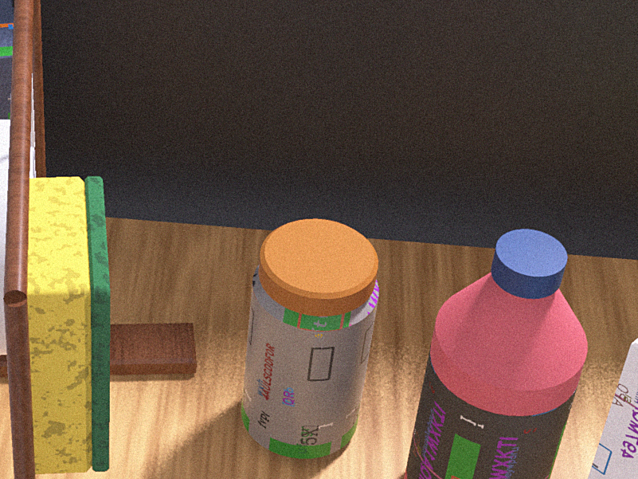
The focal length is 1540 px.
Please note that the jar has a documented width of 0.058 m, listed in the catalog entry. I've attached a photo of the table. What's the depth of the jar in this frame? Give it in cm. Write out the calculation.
Actual size: about 5.8 cm, as given
Endpoints: (247, 333), (370, 344)
Size in pixels = sqrt((370 - 247)^2 + (344 - 333)^2) = 123 px
Depth = focal length * actual size / size in pixels = 1540 * 5.8 / 123 = 72.6 cm
